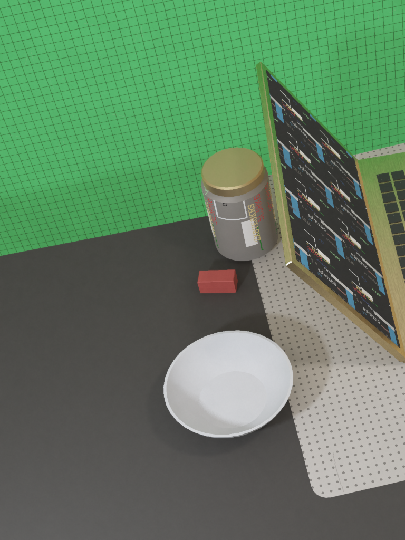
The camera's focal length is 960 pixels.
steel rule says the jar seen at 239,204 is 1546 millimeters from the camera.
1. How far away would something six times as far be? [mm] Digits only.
9276
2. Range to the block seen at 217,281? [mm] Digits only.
1592
